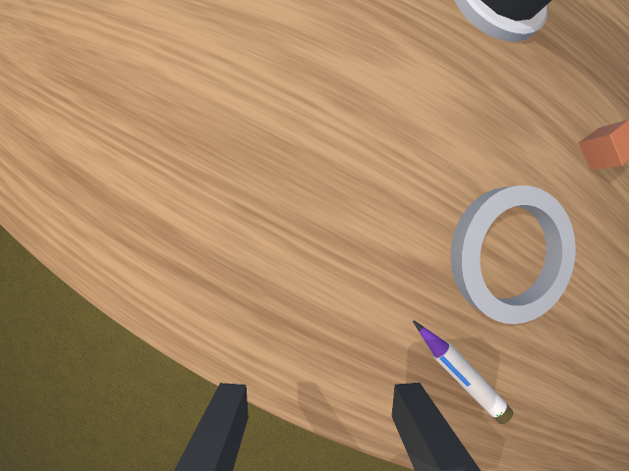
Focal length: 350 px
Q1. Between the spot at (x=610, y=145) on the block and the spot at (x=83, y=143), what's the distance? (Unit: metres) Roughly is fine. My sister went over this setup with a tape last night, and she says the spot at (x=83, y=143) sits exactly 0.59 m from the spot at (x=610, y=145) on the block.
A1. 0.59 m, going by the figure you gave.

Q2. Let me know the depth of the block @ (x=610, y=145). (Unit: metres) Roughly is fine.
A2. It's 0.27 m away.

